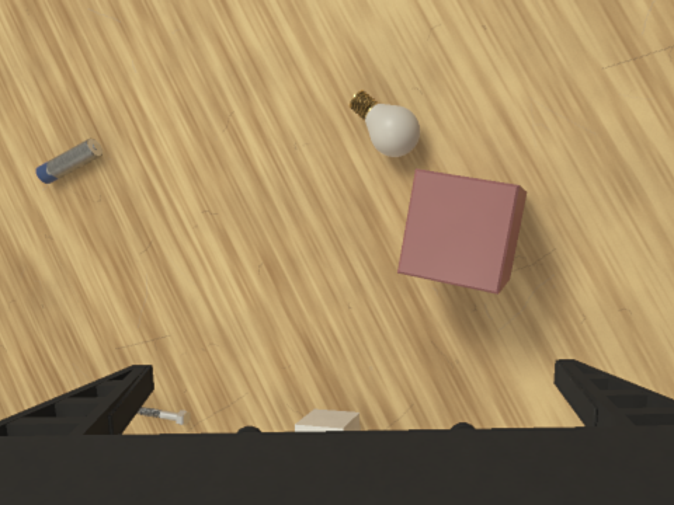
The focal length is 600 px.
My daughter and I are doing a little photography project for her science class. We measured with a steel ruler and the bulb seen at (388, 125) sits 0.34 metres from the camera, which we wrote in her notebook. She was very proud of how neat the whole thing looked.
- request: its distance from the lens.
0.34 metres
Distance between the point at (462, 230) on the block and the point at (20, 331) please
roughly 0.371 metres
